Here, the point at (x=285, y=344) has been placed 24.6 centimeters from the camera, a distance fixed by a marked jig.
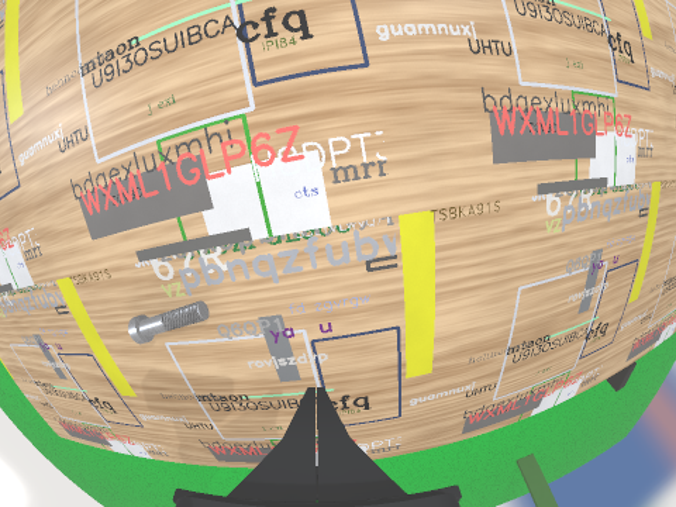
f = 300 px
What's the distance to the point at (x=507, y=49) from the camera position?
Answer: 16.4 centimeters
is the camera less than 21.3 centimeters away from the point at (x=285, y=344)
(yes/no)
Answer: No
